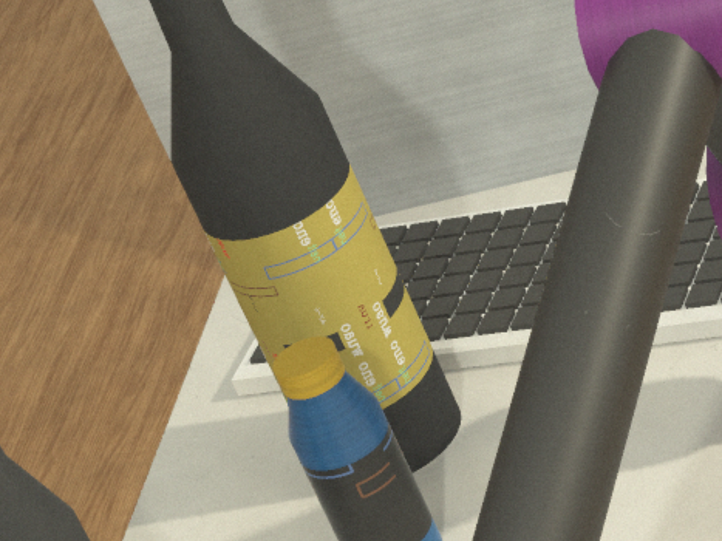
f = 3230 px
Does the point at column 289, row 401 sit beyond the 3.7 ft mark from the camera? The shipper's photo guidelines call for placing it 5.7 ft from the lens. Yes
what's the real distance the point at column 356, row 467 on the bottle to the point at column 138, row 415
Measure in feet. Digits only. 5.6
